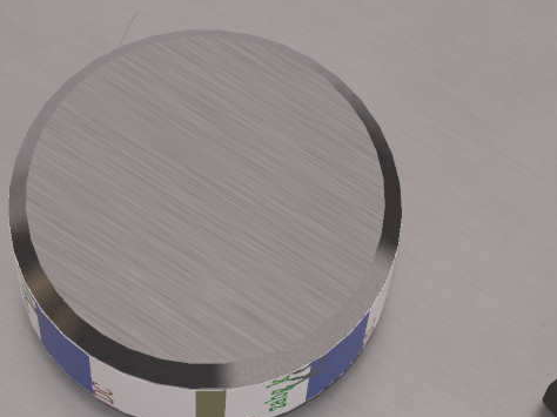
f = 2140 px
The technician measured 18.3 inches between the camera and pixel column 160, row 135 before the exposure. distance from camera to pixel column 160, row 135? 18.3 inches.
